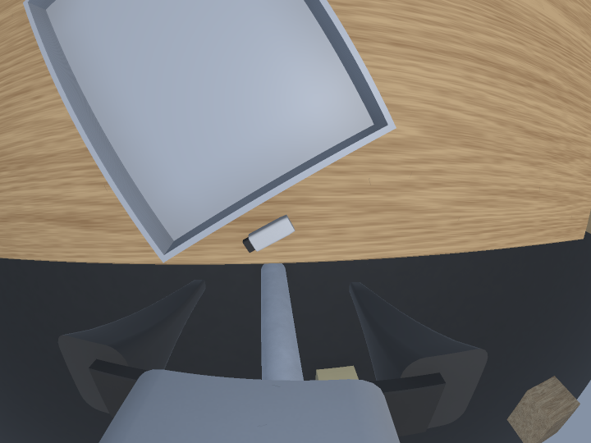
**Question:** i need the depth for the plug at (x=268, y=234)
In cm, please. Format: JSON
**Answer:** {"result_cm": 24.6}

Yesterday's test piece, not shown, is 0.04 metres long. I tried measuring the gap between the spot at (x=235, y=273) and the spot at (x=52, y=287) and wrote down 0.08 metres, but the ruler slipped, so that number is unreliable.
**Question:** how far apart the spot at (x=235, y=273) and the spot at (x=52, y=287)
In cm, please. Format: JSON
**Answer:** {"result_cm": 88}

